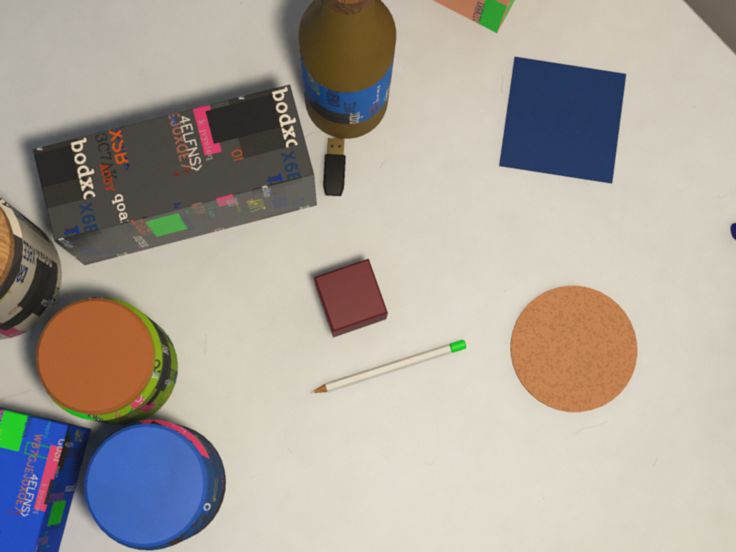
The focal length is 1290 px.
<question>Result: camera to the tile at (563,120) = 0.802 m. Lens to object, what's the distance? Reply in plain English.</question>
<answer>The depth of the tile at (563,120) is 0.802 m.</answer>
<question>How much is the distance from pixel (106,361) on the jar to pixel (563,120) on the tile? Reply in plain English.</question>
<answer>Taking depth into account, pixel (106,361) on the jar and pixel (563,120) on the tile are 0.319 m apart.</answer>
